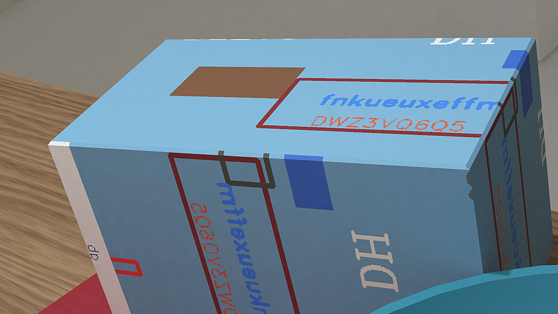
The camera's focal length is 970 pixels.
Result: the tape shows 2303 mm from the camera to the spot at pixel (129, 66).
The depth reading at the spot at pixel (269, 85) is 226 mm.
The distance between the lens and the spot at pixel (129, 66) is 2303 mm.
